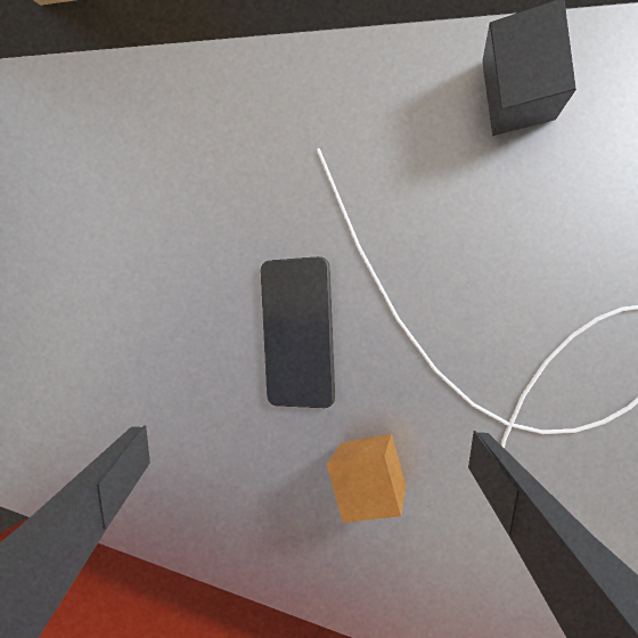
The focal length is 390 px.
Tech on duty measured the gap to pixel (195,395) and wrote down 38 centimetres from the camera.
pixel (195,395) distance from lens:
38 centimetres.
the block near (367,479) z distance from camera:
29 centimetres.
